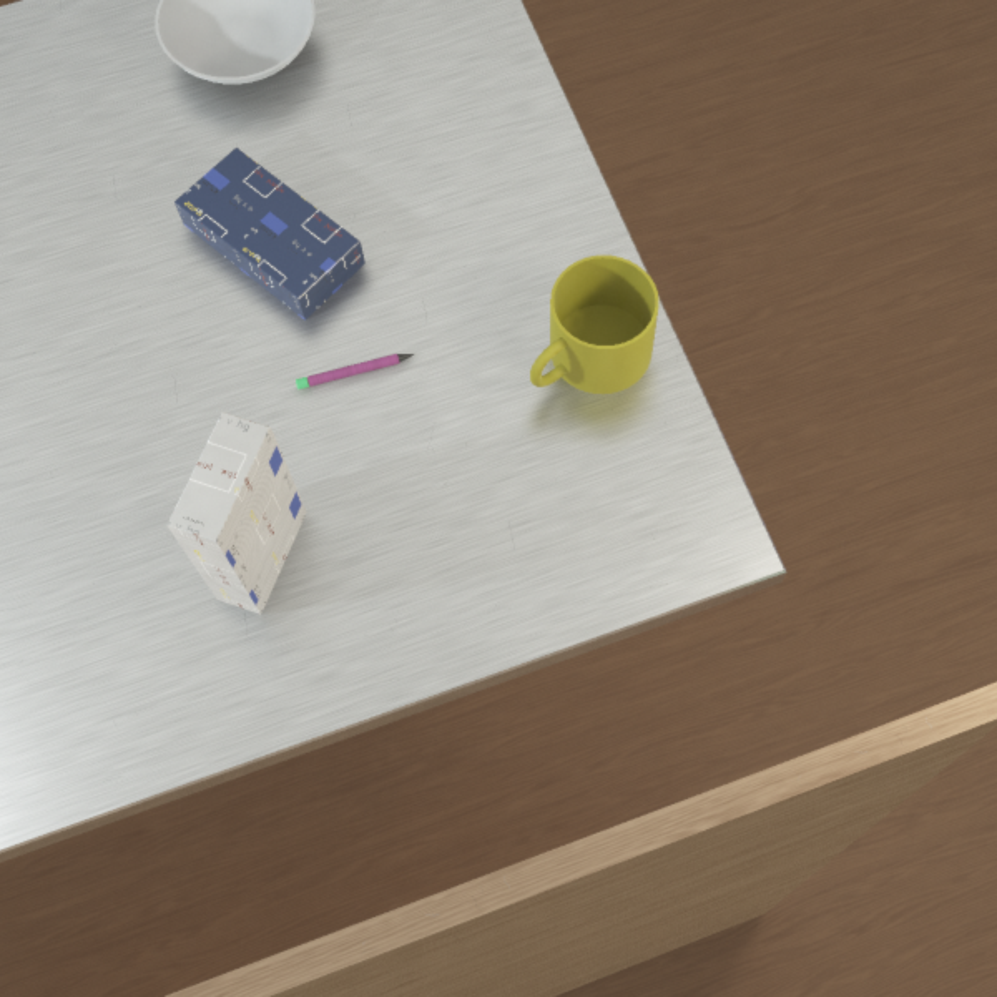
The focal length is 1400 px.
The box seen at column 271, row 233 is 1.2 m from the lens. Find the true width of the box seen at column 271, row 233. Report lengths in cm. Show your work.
Depth: about 120.0 cm (from the question)
Edge pixels: (241, 268), (298, 196)
Apparent span = sqrt((298 - 241)^2 + (268 - 196)^2) = 92 px
Actual span = depth * apparent span / focal length = 120.0 * 92 / 1400 = 7.9 cm
